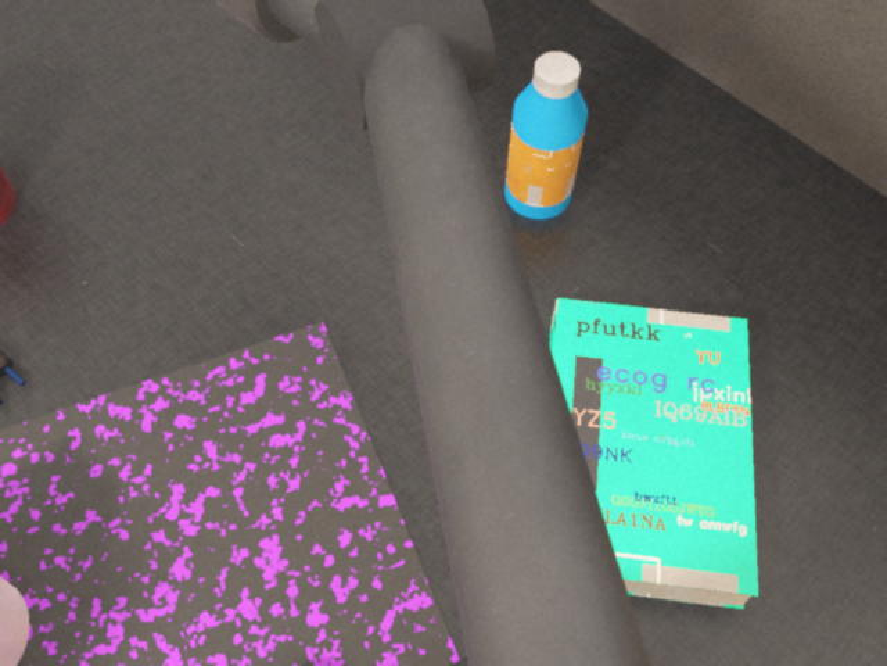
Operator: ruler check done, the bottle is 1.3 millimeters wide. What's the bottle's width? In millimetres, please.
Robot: That 1.3 millimeters doesn't fit this picture. I'd estimate 49 millimeters.
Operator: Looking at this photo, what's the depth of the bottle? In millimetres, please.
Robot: 660 millimeters.
